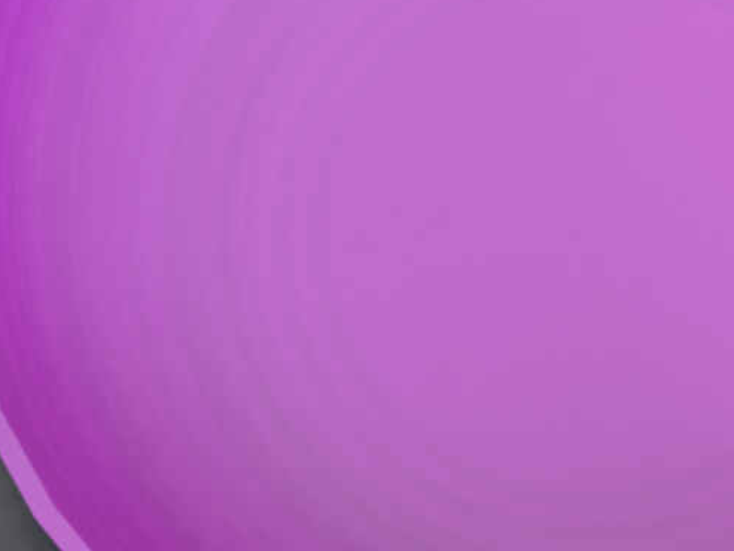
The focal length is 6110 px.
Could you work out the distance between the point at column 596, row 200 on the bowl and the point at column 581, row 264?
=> About 1 centimeter, straight-line.
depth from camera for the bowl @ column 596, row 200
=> 88.7 centimeters from the camera.
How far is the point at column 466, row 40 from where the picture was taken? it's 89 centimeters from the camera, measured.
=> Based on your figure, 89 centimeters.
